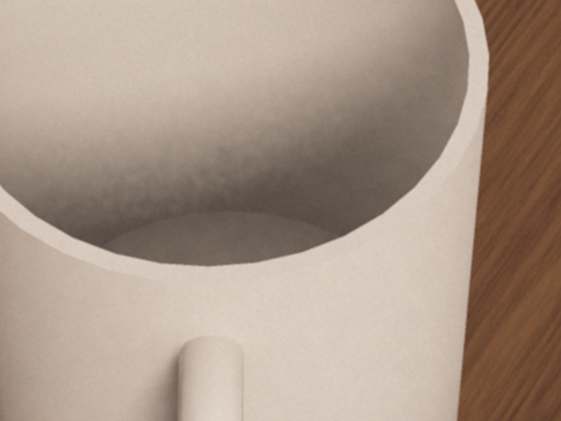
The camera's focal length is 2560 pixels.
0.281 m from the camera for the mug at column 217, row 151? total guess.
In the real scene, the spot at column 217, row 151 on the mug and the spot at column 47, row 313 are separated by 0.098 m, point to point.
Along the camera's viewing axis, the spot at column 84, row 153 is 0.477 m out.
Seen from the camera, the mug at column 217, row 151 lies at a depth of 0.492 m.
